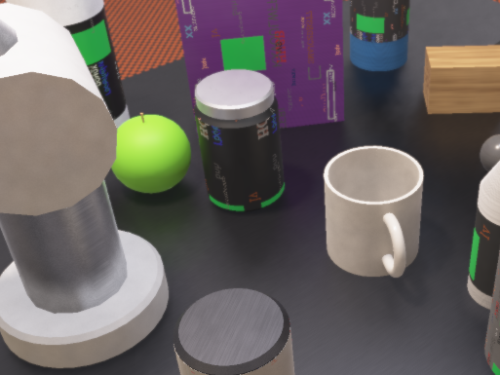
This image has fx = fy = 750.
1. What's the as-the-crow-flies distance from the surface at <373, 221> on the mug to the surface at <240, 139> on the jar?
15.1 centimetres
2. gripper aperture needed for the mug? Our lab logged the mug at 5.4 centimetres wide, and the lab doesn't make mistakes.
5.4 centimetres
